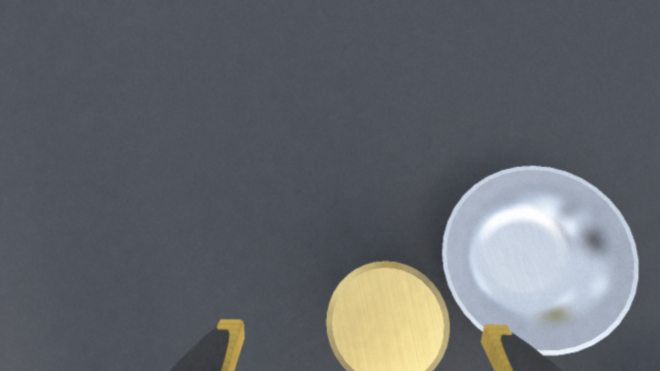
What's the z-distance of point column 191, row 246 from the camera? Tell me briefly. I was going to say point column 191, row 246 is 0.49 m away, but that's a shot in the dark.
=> Somewhere near 0.381 m.
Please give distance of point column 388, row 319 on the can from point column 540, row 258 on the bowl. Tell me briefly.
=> Around 0.172 m.
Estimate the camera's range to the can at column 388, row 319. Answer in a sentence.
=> It's 0.246 m away.
